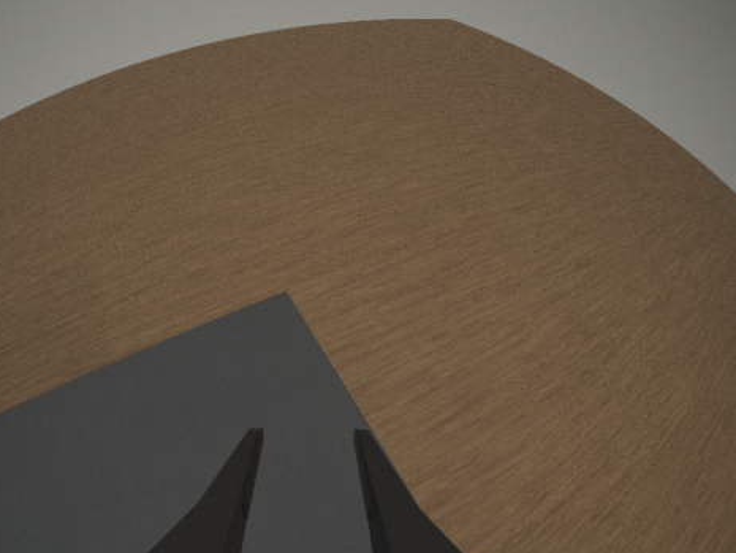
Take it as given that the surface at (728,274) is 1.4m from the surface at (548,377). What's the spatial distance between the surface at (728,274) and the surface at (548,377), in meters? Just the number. 1.4
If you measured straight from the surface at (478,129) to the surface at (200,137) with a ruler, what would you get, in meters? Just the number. 1.332
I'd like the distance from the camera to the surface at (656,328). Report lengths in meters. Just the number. 1.19
